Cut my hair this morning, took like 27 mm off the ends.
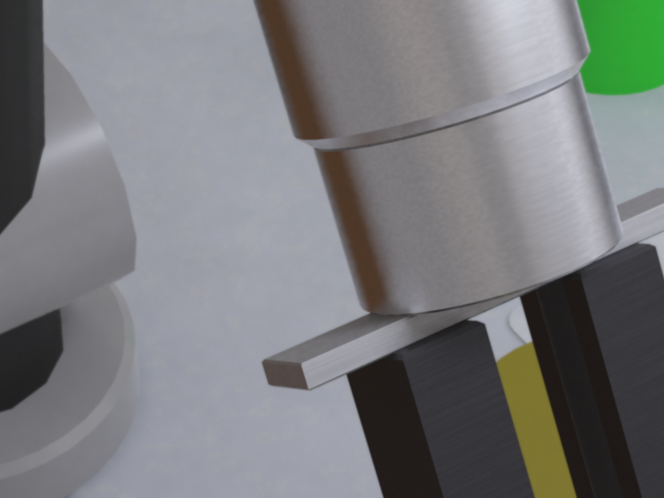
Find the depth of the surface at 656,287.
501 mm.
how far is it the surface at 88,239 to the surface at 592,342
397 mm.
